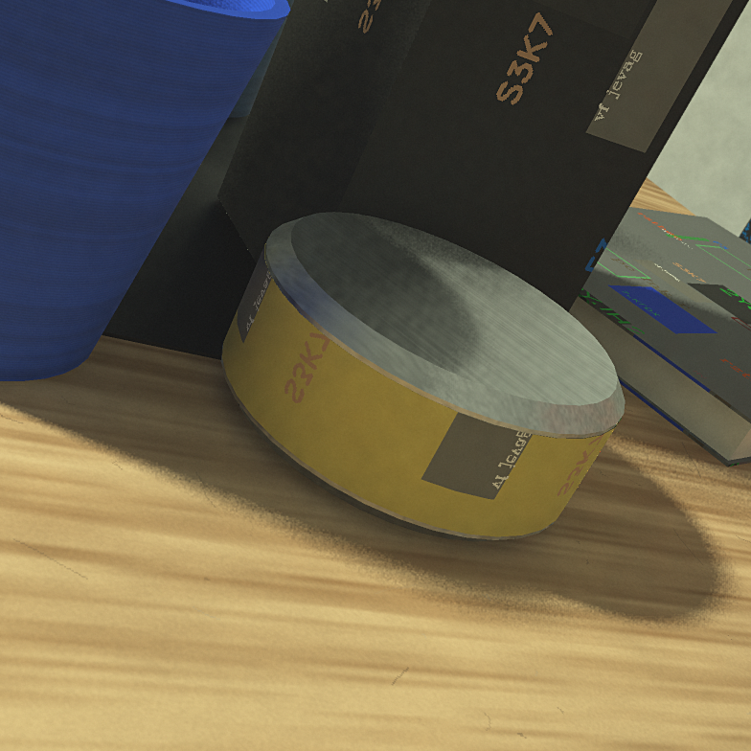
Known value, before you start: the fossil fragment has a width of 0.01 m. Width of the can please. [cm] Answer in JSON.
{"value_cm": 7.9}
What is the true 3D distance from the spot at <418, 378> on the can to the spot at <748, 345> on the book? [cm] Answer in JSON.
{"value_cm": 22}
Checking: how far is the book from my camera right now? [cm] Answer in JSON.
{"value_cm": 38}
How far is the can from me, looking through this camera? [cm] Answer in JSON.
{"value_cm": 20.6}
